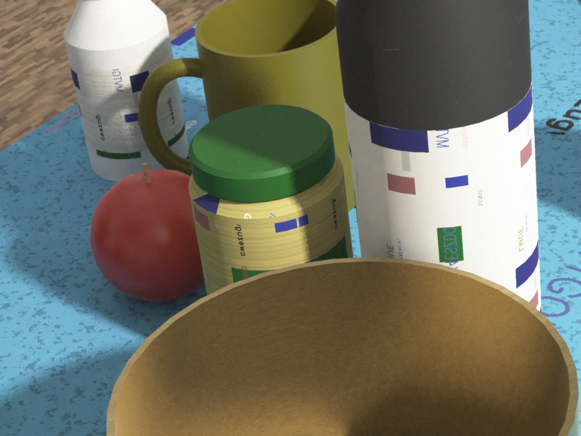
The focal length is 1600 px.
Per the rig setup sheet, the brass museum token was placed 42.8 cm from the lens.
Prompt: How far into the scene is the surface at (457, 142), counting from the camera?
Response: Looks like 62.1 cm.

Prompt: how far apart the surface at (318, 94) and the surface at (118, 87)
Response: About 12.9 cm, straight-line.

